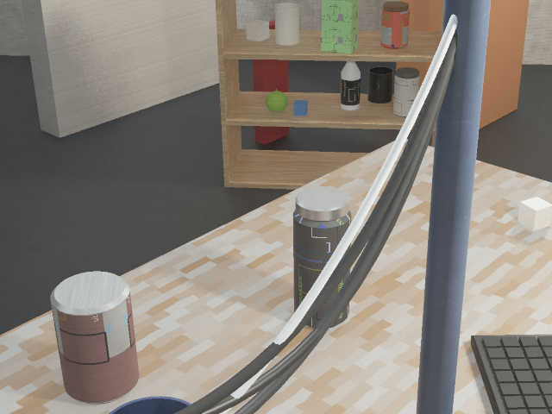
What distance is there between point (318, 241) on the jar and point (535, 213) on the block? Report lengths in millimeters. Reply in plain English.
Roughly 374 millimetres.
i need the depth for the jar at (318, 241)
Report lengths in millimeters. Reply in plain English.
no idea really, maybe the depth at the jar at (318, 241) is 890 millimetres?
Estimated at 898 millimetres.
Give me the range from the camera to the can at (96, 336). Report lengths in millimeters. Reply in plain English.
It's 808 millimetres away.
